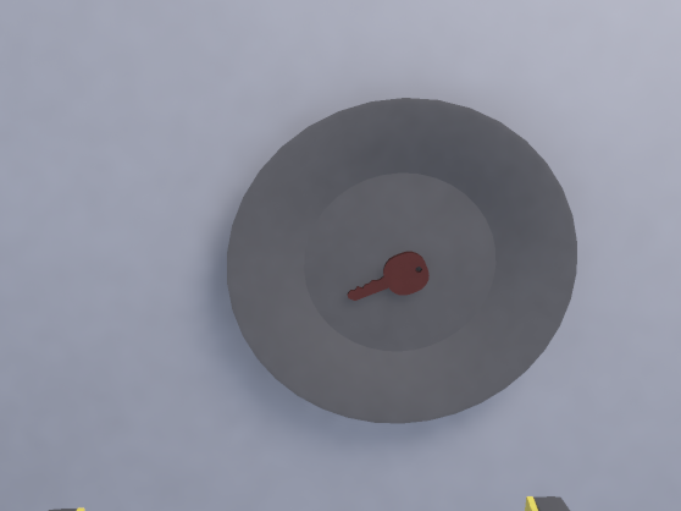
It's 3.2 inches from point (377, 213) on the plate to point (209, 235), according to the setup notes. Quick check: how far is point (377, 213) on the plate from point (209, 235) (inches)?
3.2 inches
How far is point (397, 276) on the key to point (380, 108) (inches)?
3.3 inches
